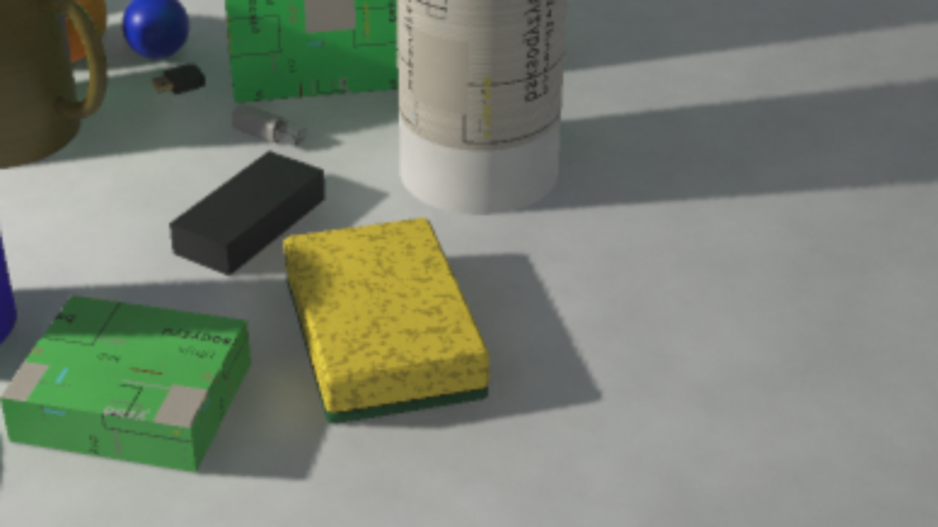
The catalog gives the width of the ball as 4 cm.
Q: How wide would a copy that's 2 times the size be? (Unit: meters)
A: 0.08
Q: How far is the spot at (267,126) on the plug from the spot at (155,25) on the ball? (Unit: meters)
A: 0.121
